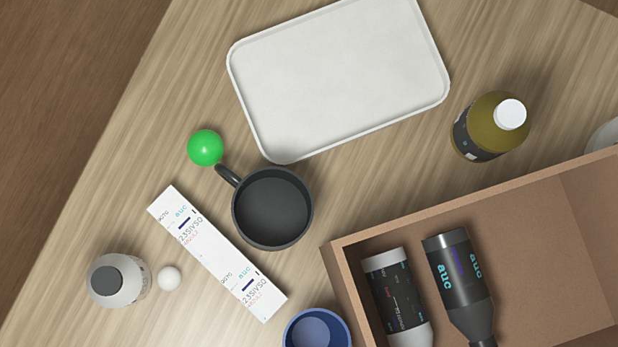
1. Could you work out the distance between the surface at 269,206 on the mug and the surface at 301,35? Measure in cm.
20.6 cm
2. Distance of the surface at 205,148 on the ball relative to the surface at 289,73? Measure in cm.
14.1 cm
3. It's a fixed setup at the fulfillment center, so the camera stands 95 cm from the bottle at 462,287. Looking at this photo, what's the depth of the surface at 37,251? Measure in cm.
163 cm
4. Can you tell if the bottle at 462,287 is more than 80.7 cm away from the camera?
yes
